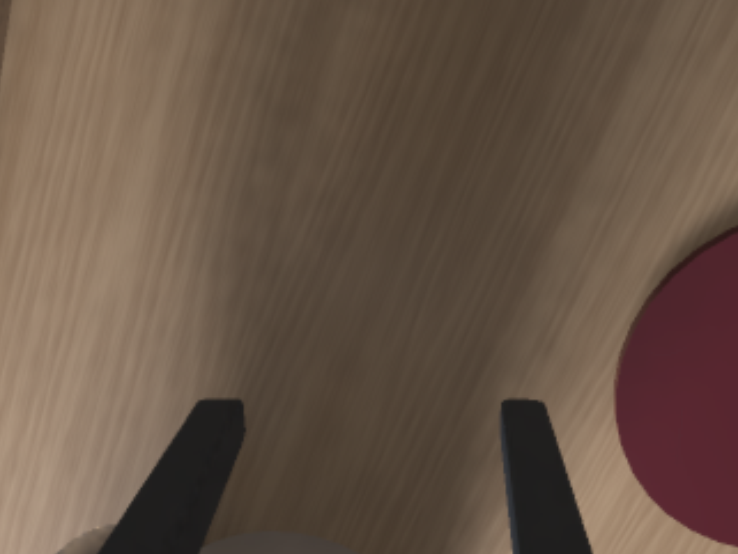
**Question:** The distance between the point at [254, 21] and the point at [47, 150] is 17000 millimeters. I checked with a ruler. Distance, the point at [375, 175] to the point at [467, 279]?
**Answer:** 31 millimeters

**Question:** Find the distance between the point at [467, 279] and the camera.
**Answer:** 221 millimeters

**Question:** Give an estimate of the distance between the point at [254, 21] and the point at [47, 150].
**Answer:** 17000 millimeters can't be right. It looks like about 54 millimeters.

